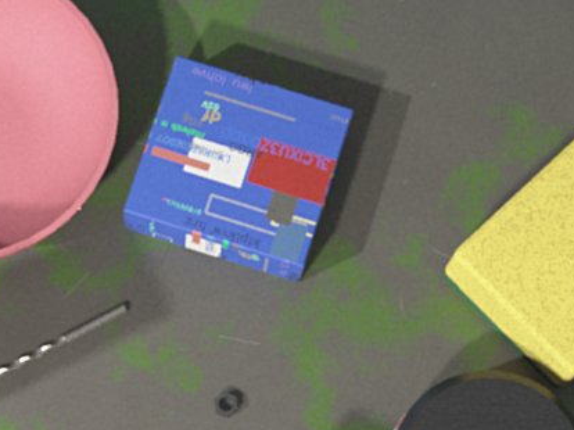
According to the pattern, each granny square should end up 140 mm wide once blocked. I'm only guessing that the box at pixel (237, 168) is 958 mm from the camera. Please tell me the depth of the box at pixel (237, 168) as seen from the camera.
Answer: The depth is 760 mm.
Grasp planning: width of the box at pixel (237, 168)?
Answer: I'd estimate 82 mm.
